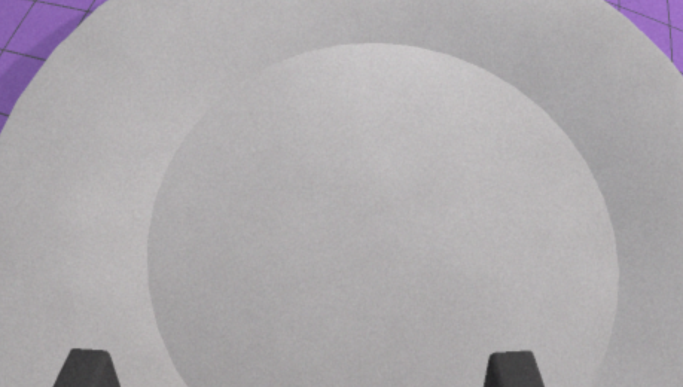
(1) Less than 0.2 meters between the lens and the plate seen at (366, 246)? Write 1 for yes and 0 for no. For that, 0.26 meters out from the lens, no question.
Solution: 0
